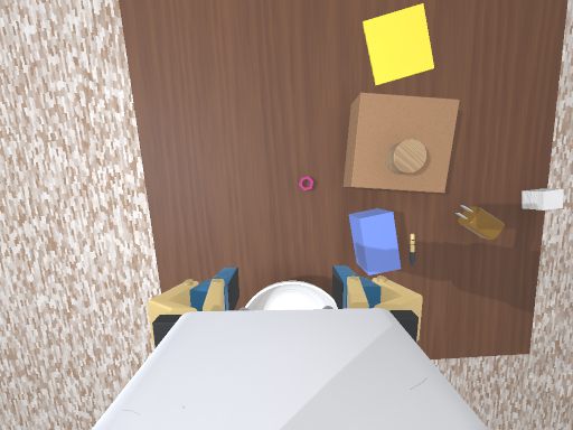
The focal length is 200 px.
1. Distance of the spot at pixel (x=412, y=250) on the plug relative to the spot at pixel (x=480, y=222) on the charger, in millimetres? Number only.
100
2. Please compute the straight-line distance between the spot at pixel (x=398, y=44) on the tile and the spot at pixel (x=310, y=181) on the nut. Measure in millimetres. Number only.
229
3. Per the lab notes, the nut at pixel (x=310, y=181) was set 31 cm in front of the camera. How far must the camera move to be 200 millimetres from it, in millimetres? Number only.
110
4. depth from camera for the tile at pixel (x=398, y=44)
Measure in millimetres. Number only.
294
